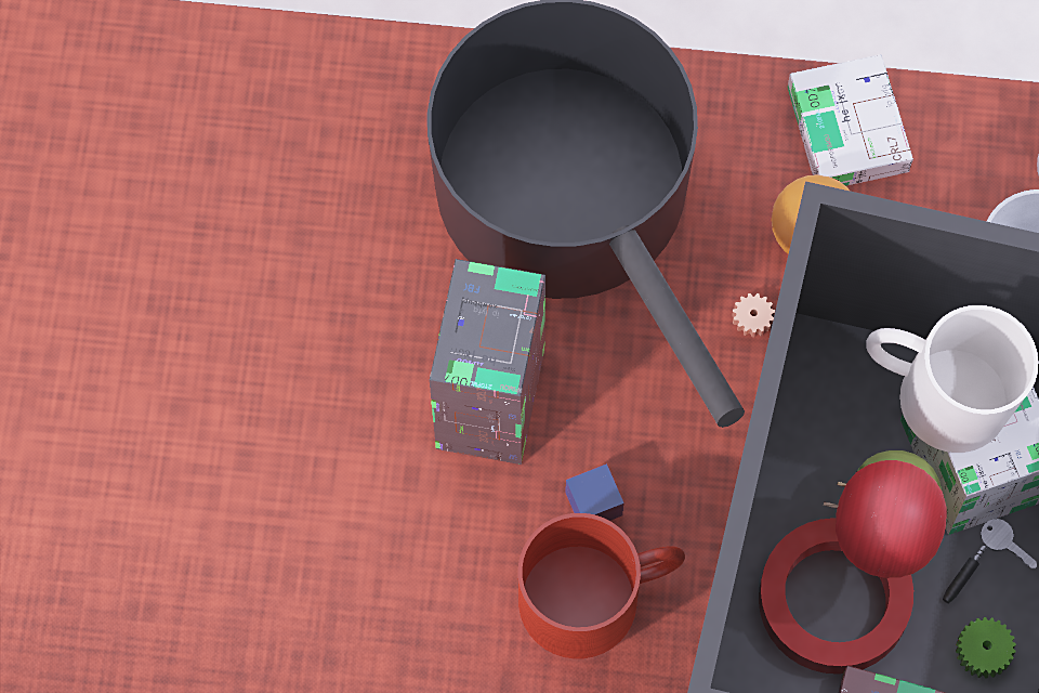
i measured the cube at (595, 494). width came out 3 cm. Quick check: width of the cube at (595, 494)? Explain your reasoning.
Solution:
Physical size ≈ 3.0 cm (as stated)
There's nothing to calculate: the width is 3.0 cm.
